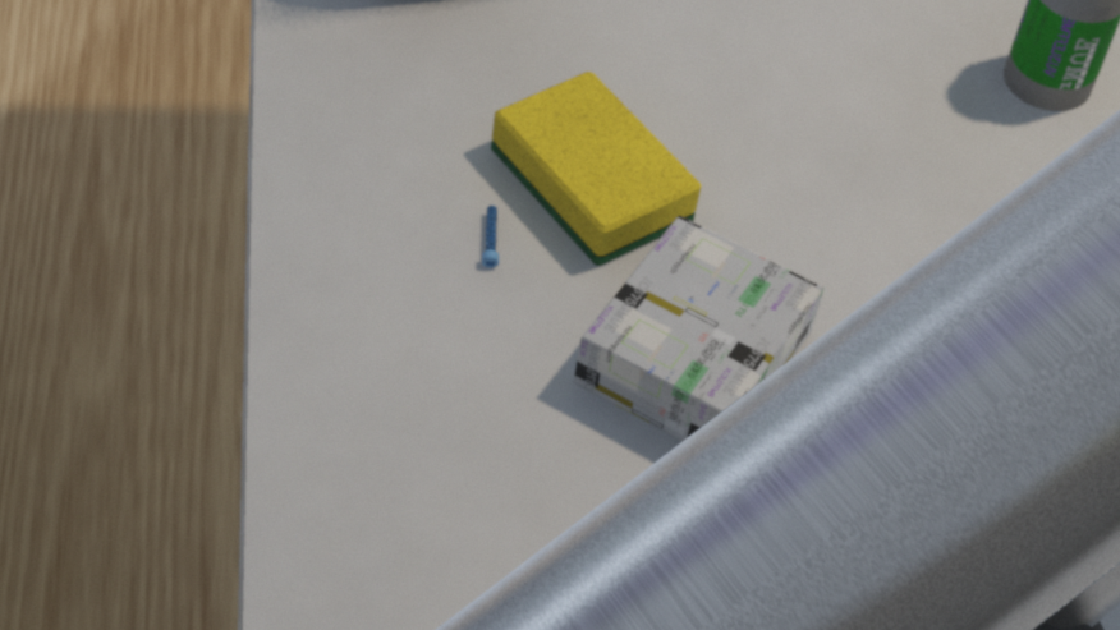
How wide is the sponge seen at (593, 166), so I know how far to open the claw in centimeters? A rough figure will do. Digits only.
6
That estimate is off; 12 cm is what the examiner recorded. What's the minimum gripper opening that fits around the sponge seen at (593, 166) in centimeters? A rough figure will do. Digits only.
12
